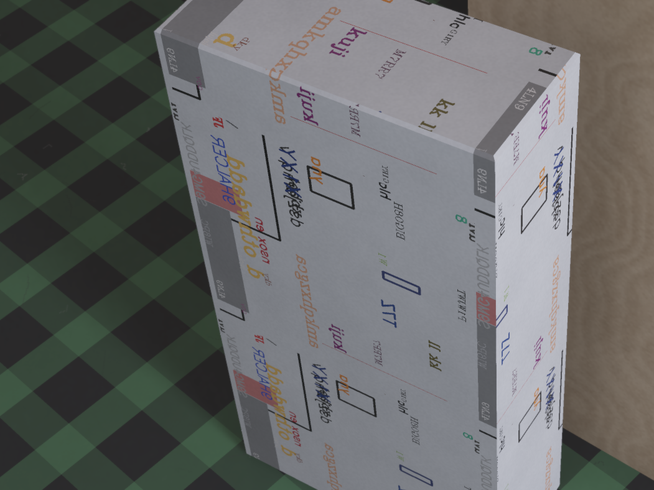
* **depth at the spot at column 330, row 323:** 0.38 metres
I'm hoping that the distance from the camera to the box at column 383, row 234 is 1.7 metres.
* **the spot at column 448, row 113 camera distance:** 0.31 metres
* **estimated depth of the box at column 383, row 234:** 0.34 metres
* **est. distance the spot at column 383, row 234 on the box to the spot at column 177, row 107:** 0.06 metres
